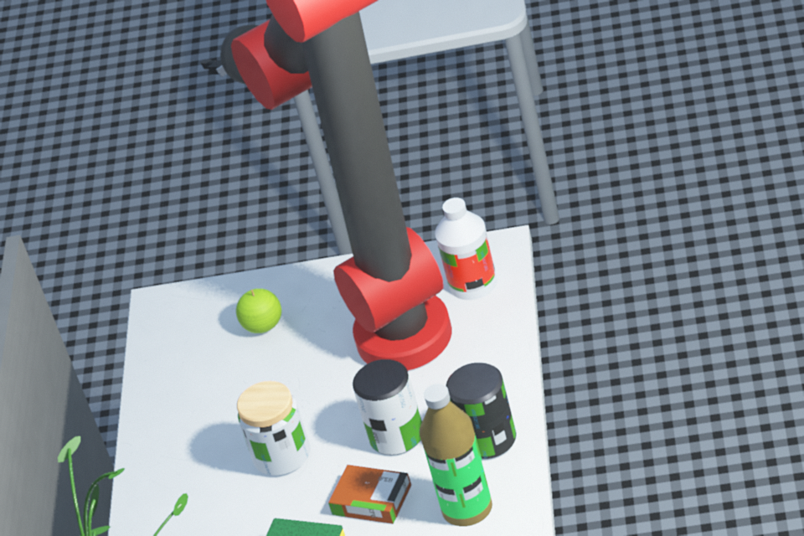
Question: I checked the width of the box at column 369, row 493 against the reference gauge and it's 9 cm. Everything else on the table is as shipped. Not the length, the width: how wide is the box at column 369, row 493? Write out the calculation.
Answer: Actual size = 9.0 cm (from the question)
So the width is 9.0 cm.
